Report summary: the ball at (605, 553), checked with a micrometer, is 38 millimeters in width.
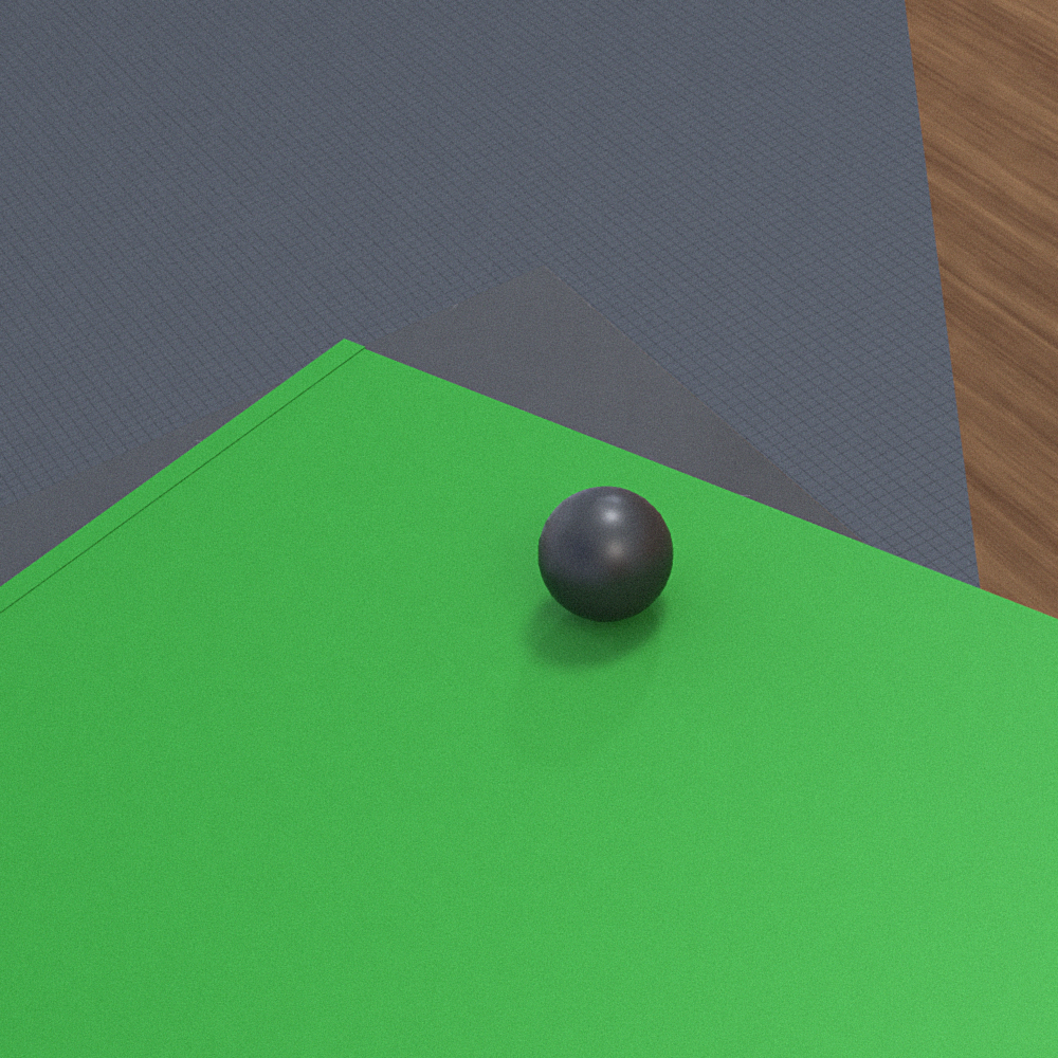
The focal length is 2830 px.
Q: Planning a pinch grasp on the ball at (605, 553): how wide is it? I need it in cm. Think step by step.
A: Real size ≈ 3.8 cm (given)
Answer: 3.8 cm
